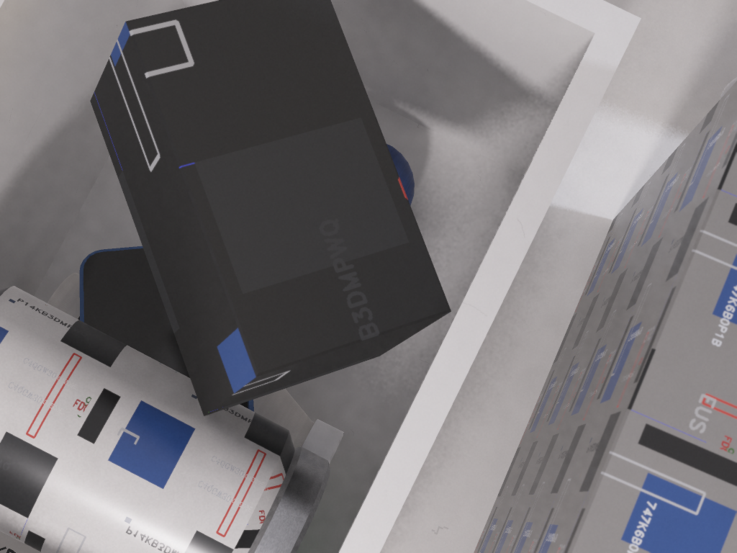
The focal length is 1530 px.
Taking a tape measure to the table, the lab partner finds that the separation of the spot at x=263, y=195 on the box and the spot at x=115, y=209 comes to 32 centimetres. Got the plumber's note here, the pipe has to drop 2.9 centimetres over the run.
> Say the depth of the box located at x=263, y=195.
The camera is 66 centimetres from the box located at x=263, y=195.
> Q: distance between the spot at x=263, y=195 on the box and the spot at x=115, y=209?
It's 32 centimetres.
